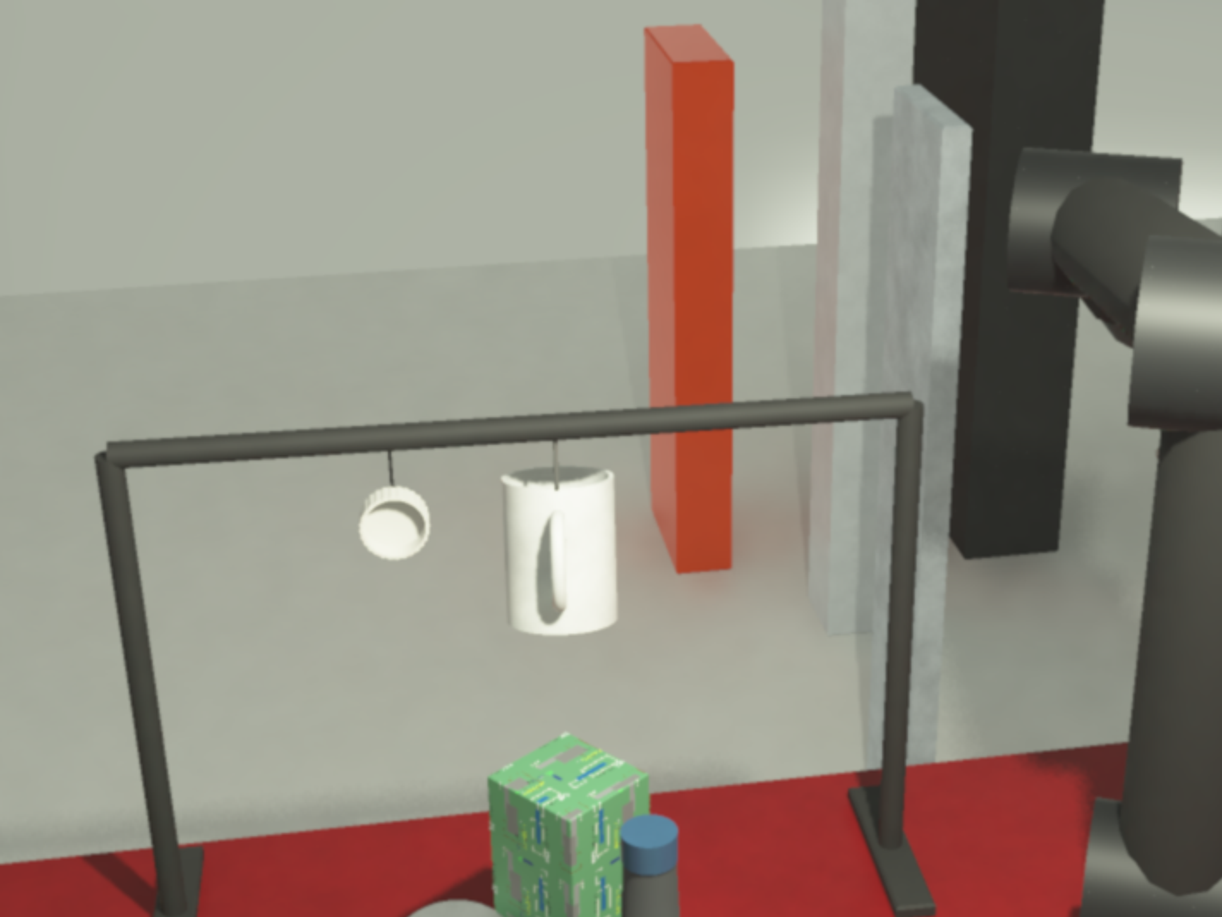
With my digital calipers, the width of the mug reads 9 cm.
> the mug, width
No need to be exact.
9 cm
